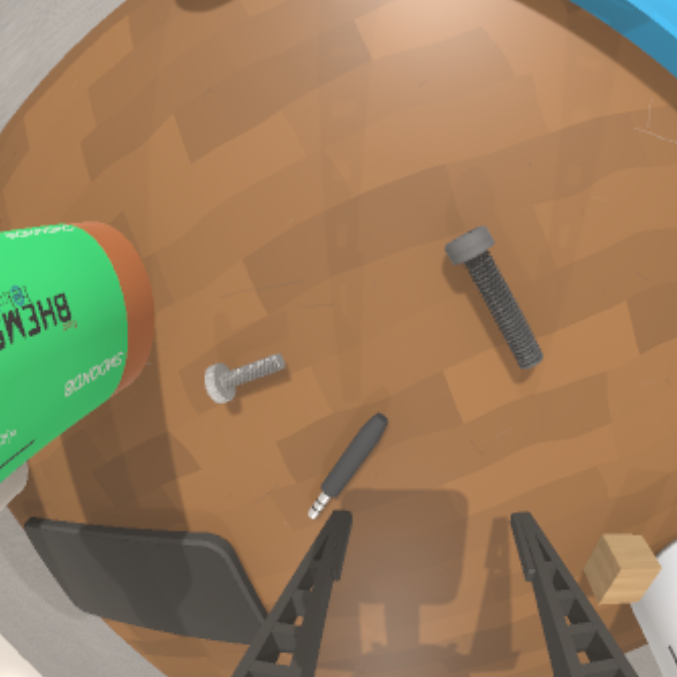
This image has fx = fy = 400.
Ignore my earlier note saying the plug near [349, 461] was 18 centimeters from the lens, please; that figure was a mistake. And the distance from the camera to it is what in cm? 12
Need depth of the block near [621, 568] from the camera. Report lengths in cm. 9.9
